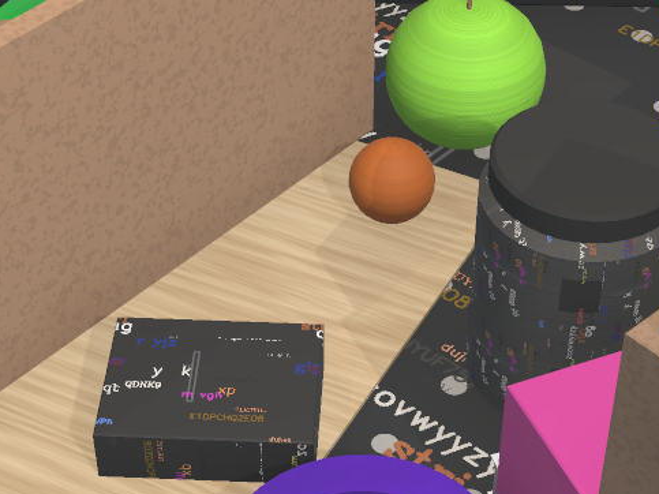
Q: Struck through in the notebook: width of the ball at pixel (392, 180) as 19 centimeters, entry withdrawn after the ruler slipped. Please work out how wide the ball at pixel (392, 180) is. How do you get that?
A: Depth ≈ 82.5 cm
Edges: (349, 180), (434, 180)
Span in the image = 434 - 349 = 85 px
Focal length ≈ 1690 px
True span = depth × span in the image / focal length = 82.5 × 85 / 1690 = 4.1 cm
